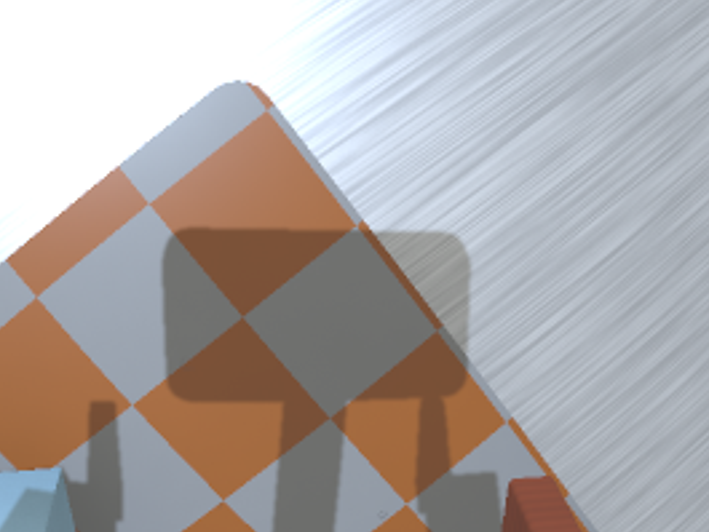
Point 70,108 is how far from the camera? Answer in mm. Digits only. 194
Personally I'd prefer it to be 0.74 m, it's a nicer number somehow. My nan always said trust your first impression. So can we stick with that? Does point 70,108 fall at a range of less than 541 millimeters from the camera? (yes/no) Yes
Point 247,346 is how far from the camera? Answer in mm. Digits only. 217
